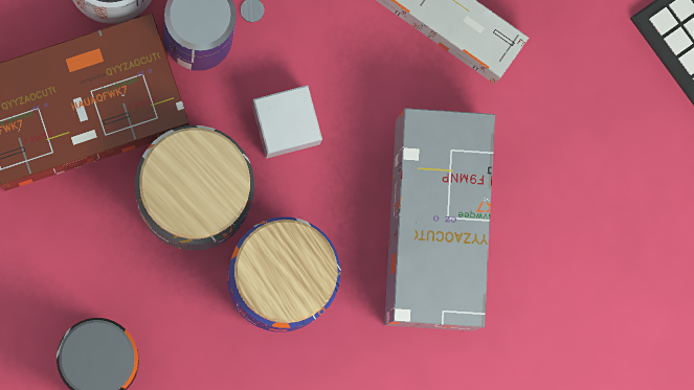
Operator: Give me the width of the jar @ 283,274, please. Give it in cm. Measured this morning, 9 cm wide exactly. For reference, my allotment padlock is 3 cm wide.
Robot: 9
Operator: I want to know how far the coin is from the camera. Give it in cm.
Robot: 242
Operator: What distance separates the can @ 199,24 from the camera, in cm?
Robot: 228
